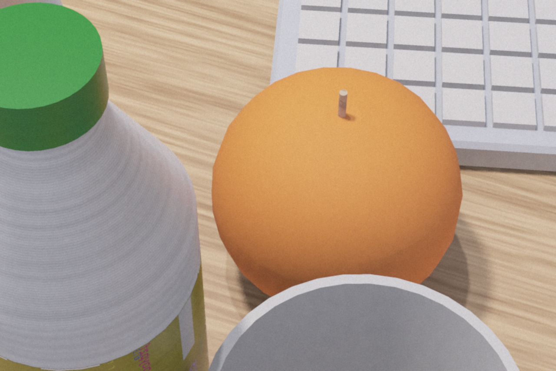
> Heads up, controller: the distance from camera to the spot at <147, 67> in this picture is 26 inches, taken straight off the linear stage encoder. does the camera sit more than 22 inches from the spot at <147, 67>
Yes.
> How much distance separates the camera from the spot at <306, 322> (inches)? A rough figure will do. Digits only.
18
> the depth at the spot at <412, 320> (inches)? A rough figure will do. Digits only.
18
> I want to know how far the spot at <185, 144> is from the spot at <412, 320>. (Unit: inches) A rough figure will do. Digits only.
8
